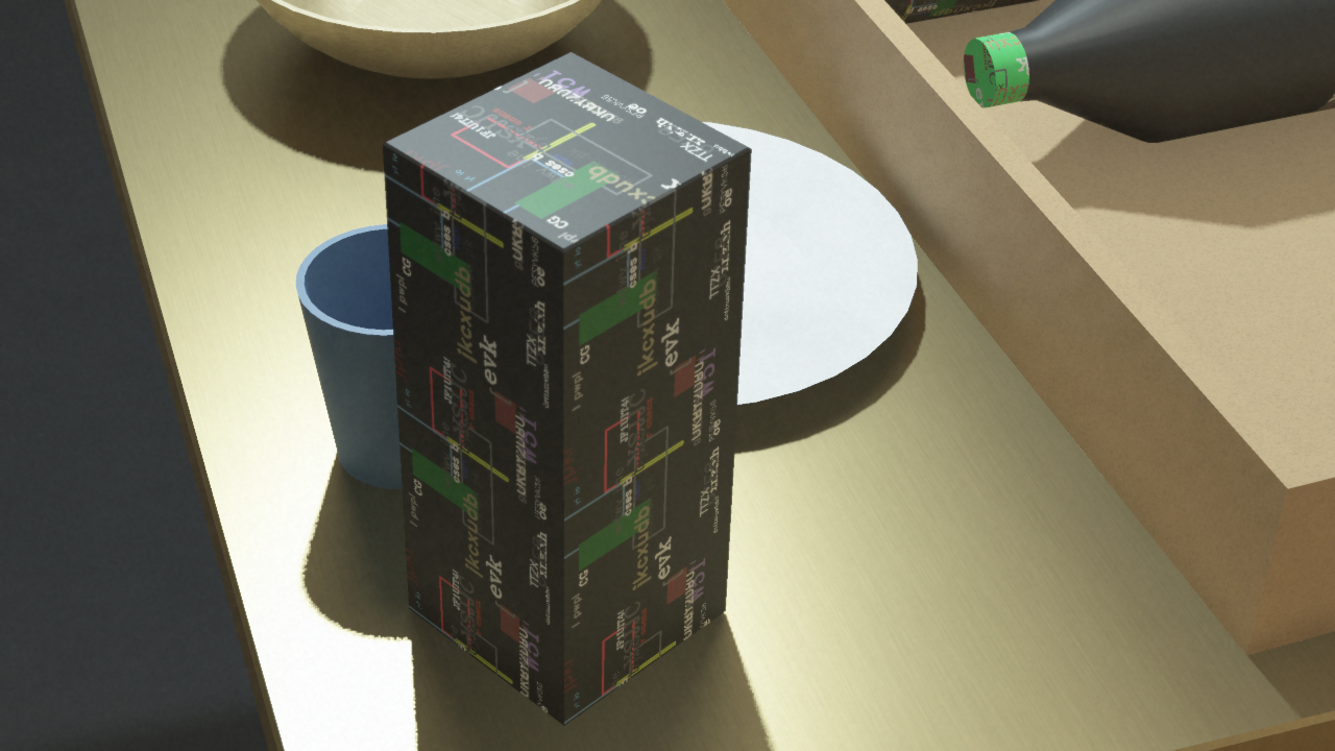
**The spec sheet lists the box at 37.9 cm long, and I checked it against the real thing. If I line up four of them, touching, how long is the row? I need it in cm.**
151.6 cm

